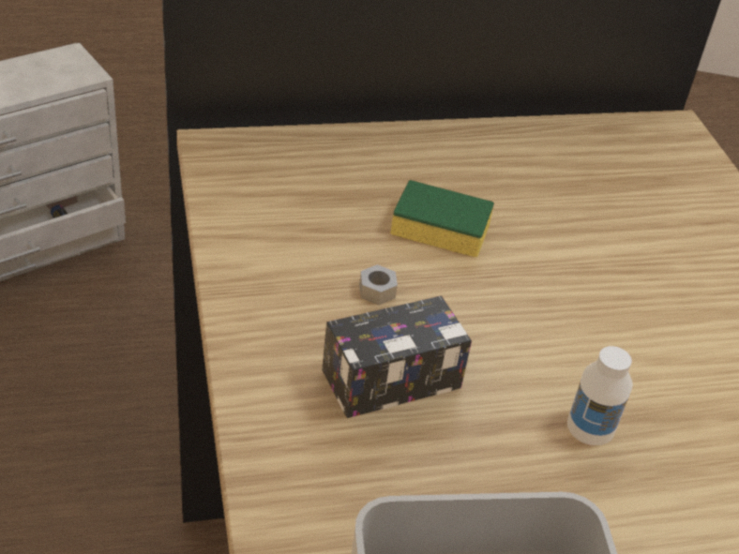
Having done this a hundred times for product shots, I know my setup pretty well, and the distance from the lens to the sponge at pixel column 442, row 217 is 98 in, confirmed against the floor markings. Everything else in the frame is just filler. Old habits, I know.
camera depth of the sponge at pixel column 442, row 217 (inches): 98
